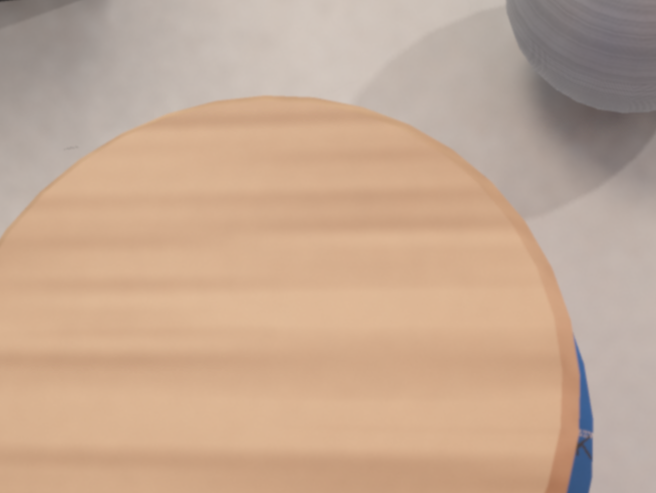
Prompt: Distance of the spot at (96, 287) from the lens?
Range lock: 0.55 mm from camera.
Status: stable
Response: That 0.55 mm doesn't fit this picture. I'd estimate 123 mm.

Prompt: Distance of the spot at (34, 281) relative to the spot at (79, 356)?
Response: About 12 mm.

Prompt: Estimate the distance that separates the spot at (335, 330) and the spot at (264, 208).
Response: About 18 mm.

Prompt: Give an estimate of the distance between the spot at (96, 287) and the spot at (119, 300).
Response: About 3 mm.

